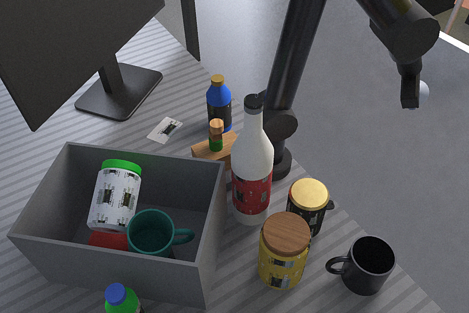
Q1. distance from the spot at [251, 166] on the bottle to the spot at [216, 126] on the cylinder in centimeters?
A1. 18.6 cm

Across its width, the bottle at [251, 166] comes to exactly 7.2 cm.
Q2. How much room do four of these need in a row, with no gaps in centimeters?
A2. 28.8 cm

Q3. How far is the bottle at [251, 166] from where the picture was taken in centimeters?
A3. 63.5 cm

